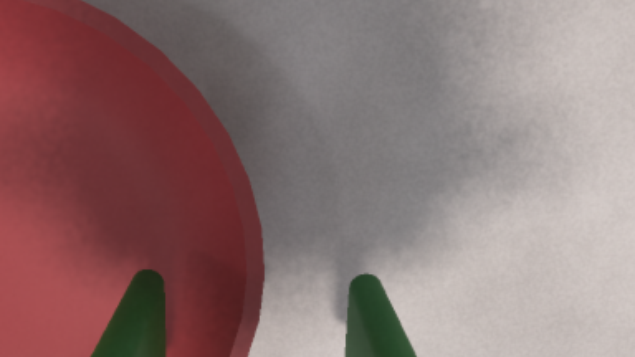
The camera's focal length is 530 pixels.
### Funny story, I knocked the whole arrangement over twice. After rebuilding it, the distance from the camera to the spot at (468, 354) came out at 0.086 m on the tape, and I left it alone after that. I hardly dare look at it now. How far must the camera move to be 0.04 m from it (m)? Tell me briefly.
That comes to 0.046 m.

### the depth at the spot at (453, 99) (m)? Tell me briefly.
That's 0.076 m.

